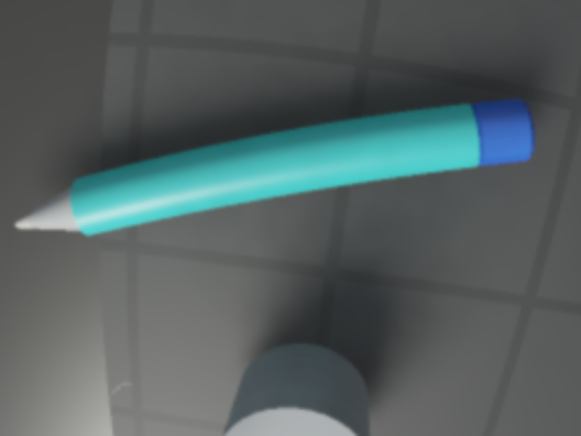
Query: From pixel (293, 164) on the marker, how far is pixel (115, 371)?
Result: About 8.1cm.
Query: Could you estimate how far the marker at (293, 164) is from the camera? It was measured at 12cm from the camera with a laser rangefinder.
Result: 12cm.
